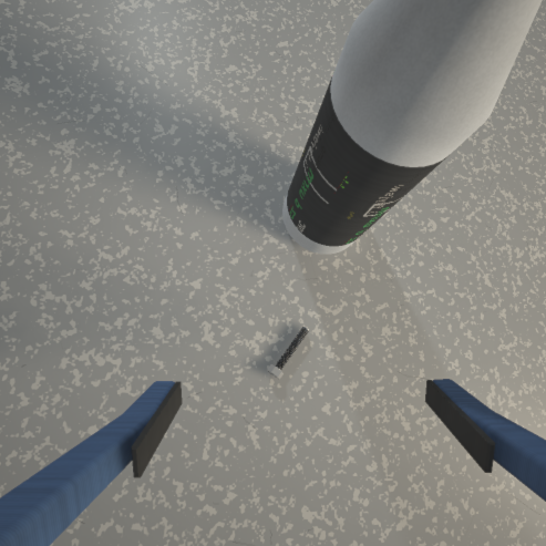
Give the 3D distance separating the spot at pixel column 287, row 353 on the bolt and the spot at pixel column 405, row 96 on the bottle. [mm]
It's about 134 mm.
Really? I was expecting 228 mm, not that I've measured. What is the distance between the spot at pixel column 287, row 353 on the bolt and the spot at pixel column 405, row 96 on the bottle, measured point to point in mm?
Roughly 134 mm.
